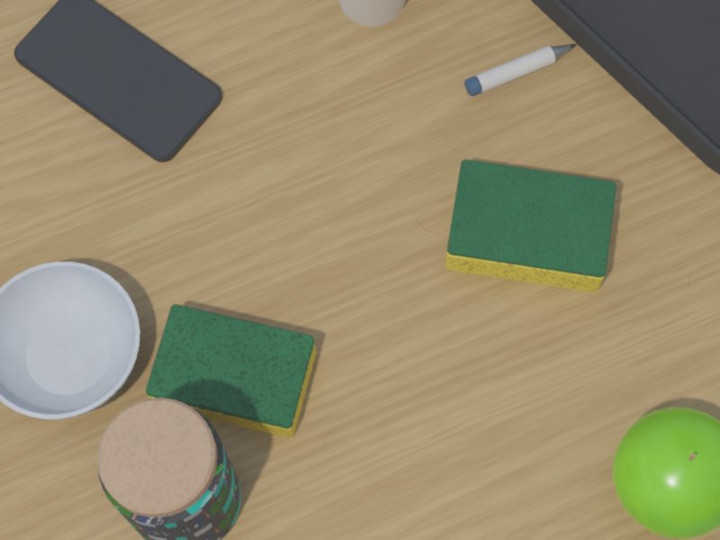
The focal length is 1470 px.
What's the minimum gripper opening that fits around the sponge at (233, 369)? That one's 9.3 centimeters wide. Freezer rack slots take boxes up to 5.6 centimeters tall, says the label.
9.3 centimeters
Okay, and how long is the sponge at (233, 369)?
Around 13.8 centimeters
